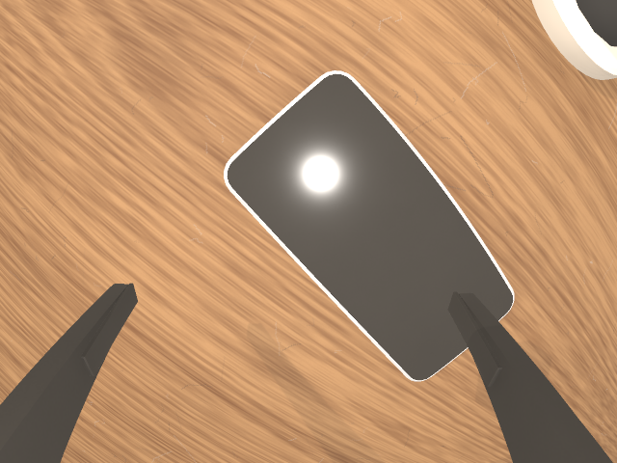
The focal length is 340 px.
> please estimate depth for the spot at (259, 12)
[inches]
5.3 inches, roughly.
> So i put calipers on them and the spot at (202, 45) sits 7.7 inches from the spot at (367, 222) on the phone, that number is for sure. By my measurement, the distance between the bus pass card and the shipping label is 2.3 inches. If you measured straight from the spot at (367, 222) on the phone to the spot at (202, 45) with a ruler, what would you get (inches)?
I get 7.7 inches.
